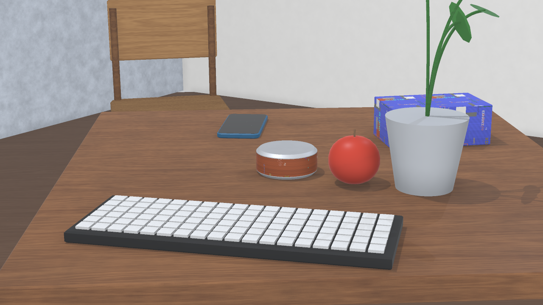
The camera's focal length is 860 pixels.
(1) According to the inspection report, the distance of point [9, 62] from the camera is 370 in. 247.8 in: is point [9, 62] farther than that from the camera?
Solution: yep
